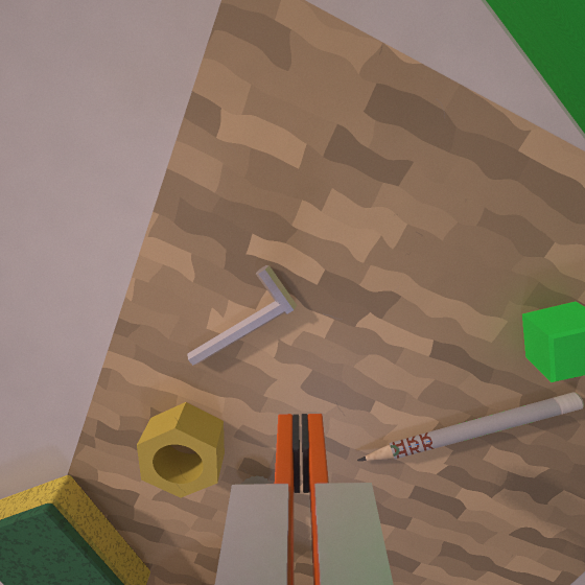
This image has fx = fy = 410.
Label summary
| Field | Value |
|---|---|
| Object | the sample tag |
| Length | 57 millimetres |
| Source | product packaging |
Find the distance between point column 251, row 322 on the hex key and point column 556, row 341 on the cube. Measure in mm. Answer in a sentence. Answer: Measured in 3D, the distance from point column 251, row 322 on the hex key to point column 556, row 341 on the cube is 129 millimetres.
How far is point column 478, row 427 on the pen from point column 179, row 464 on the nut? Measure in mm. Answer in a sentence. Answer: From point column 478, row 427 on the pen to point column 179, row 464 on the nut it is 156 millimetres.
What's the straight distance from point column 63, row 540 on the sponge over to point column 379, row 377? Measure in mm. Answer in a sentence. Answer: The segment joining point column 63, row 540 on the sponge and point column 379, row 377 has a length of 187 millimetres.
